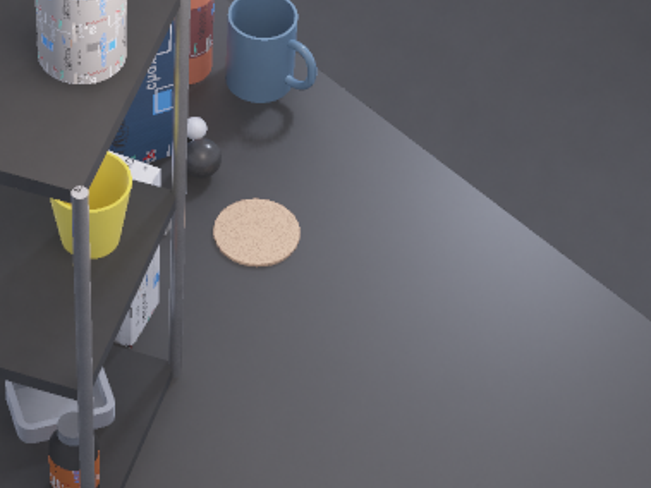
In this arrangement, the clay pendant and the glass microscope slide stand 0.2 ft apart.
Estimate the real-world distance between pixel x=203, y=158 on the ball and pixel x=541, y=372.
1.4 ft.
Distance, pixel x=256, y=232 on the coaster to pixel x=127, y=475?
1.1 ft.
